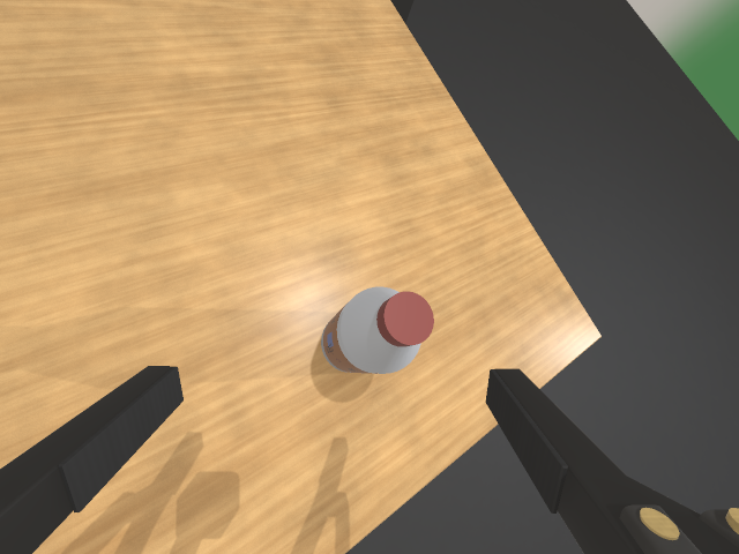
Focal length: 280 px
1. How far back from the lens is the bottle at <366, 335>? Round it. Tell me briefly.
Maybe 17cm.
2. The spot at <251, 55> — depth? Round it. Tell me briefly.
Maybe 36cm.
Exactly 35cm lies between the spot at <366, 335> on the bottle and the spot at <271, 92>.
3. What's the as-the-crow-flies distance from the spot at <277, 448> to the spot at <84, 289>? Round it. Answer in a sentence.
I get 22cm.
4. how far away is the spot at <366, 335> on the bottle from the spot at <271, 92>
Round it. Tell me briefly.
From what you told me, 35cm.
